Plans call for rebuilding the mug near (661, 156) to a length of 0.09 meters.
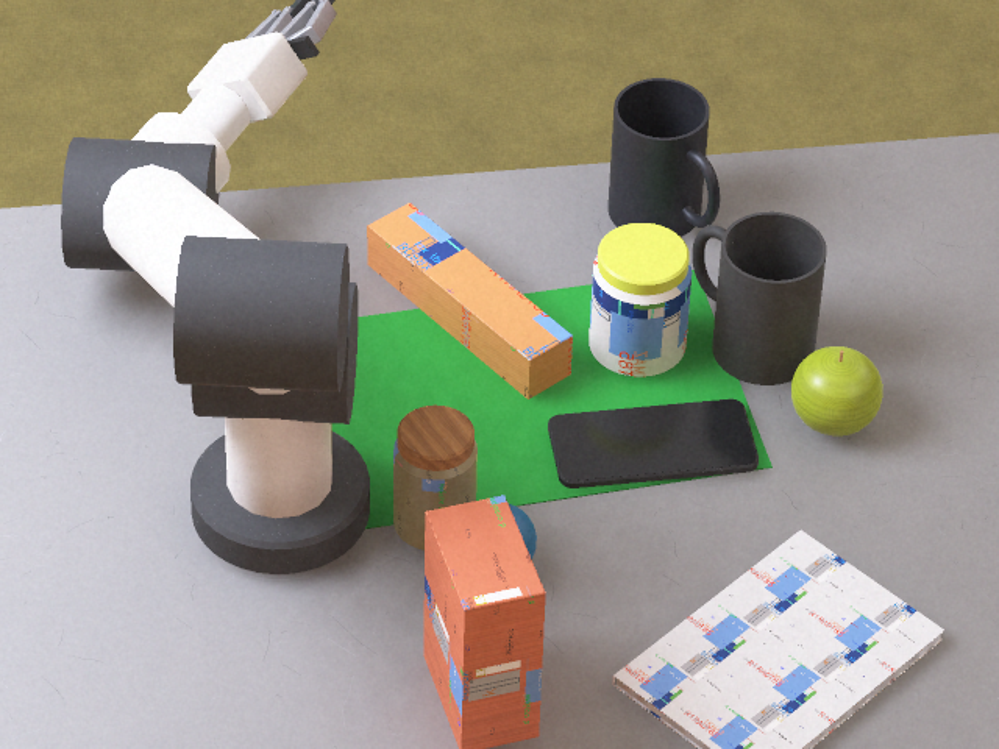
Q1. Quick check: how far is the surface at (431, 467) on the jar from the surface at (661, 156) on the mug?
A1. Approx. 0.4 meters.

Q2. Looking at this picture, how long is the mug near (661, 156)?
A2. Approx. 0.12 meters.

